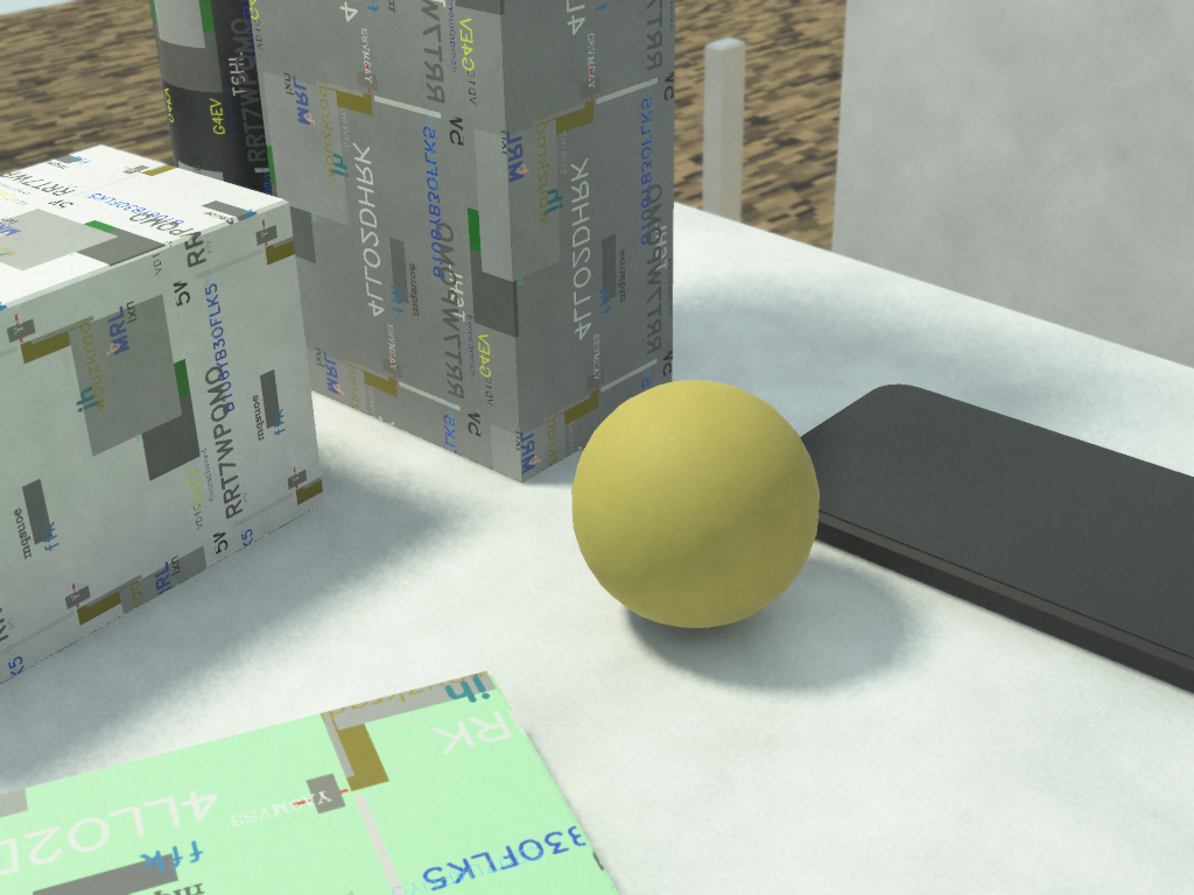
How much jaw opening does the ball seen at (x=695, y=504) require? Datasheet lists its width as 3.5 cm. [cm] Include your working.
Actual size = 3.5 cm (your figure)
No estimate is needed, so the answer is 3.5 cm.
